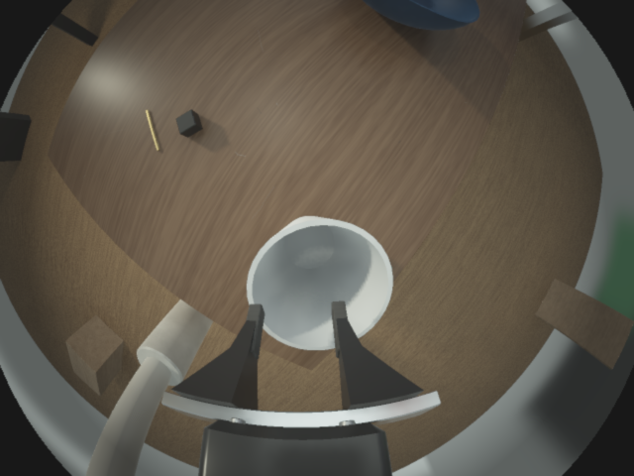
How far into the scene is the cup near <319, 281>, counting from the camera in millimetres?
201 millimetres

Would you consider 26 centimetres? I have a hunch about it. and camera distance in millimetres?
201 millimetres

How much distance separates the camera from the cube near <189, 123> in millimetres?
163 millimetres

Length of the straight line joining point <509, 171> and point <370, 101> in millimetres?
1431 millimetres

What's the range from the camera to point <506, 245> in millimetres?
1048 millimetres

